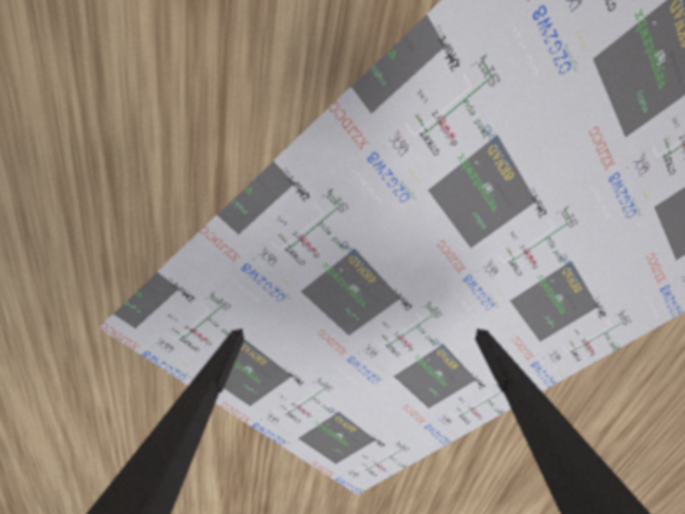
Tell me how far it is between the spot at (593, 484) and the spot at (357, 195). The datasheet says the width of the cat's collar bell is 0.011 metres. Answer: 0.121 metres
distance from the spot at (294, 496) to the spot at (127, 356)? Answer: 0.16 metres
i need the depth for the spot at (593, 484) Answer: 0.07 metres
